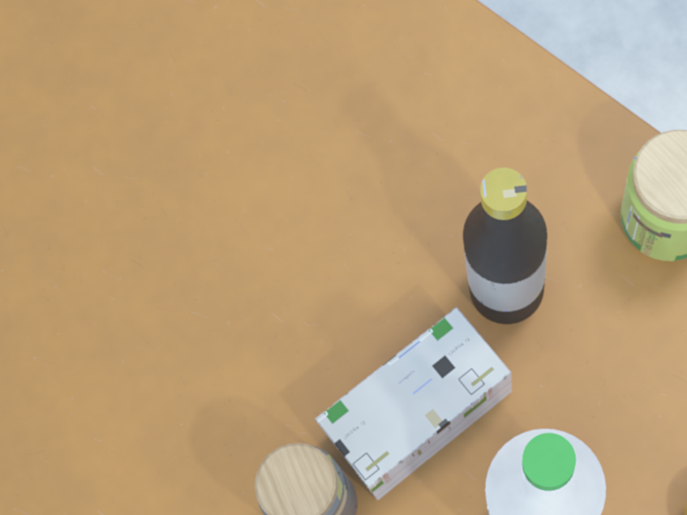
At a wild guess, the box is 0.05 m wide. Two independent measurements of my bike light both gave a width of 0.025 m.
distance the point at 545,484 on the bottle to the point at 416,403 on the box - 0.26 m
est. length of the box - 0.13 m
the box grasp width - 0.08 m
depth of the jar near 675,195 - 1.04 m
